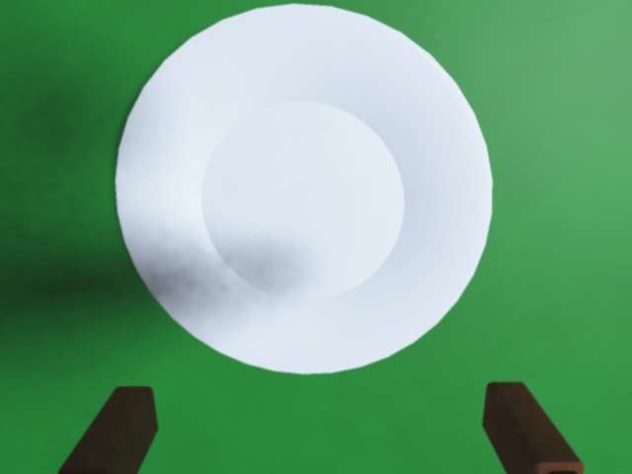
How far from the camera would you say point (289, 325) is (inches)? 9.6
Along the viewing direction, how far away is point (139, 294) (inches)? 10.1
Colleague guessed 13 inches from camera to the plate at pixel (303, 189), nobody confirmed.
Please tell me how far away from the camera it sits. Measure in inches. 8.9
